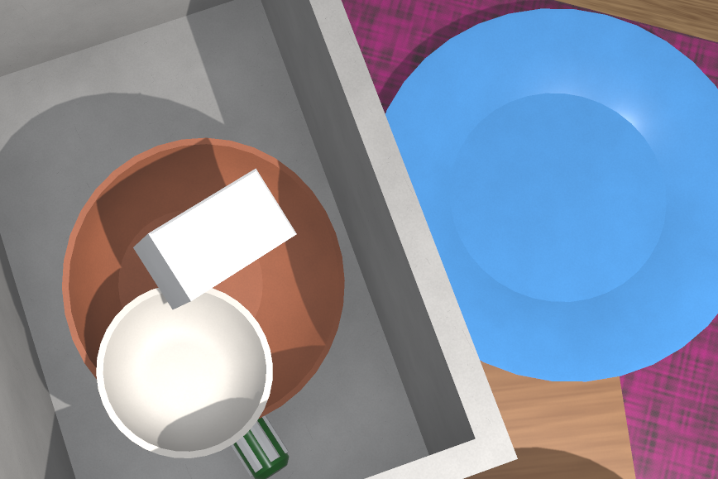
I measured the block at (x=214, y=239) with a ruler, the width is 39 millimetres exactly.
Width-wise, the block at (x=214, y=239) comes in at 39 millimetres.
